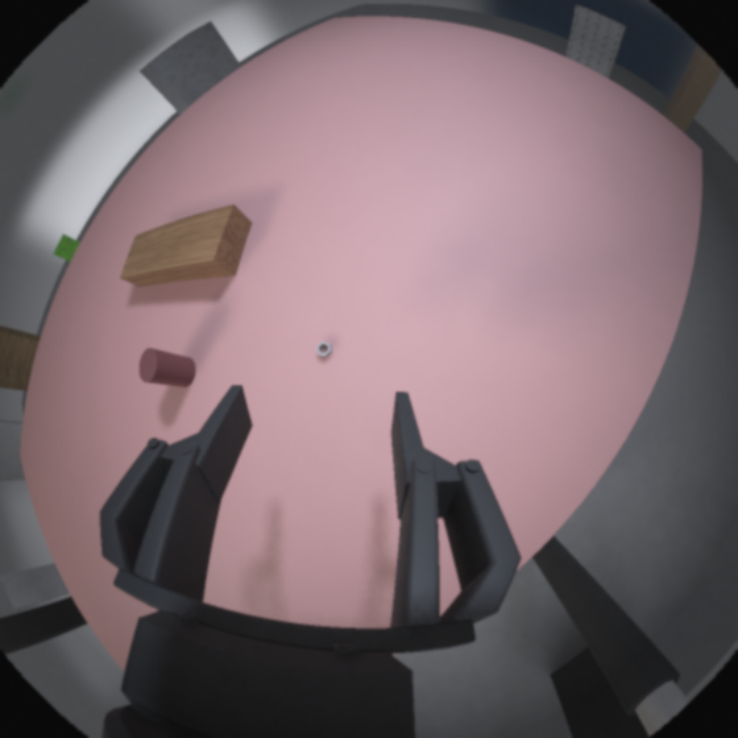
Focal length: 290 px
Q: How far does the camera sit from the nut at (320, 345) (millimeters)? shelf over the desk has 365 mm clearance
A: 201 mm
